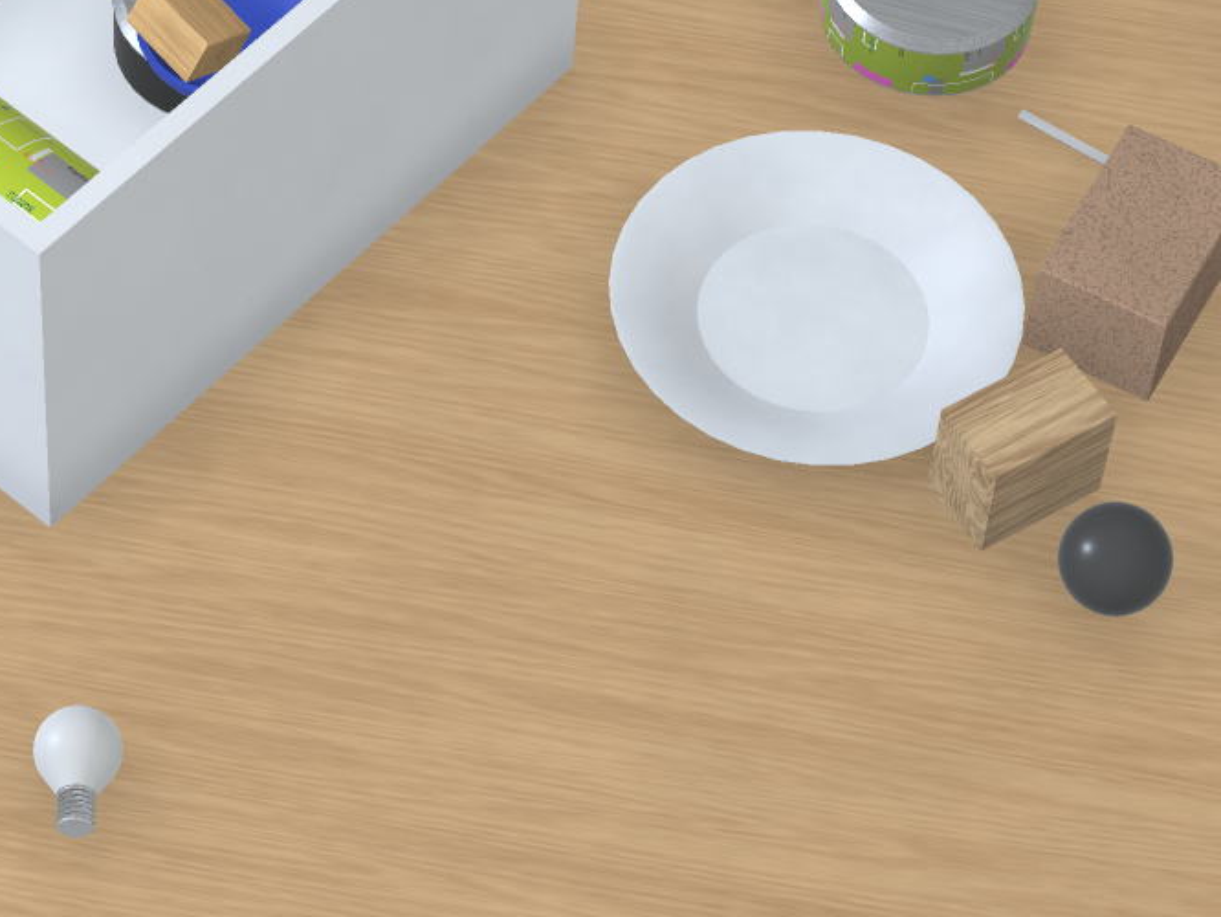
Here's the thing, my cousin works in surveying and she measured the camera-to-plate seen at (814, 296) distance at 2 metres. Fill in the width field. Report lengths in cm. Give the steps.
Distance: about 200.0 cm, as given
Endpoints: (610, 270), (1021, 325)
Apparent size = sqrt((1021 - 610)^2 + (325 - 270)^2) = 415 px
Focal length: about 5330 px
Physical size = distance * apparent size / focal length = 200.0 * 415 / 5330 = 15.6 cm
